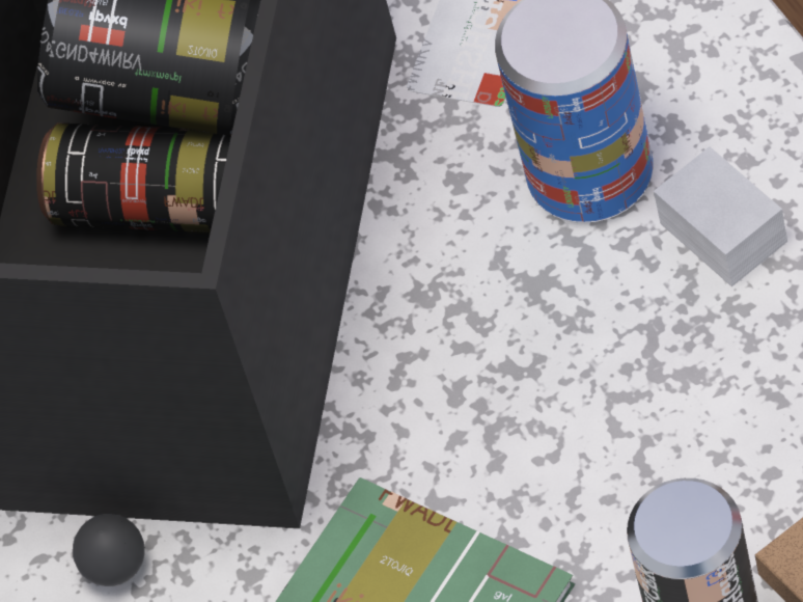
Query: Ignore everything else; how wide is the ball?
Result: 0.1 feet
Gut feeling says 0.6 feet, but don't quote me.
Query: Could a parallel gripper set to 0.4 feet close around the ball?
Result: yes
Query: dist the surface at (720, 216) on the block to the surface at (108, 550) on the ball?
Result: 1.1 feet
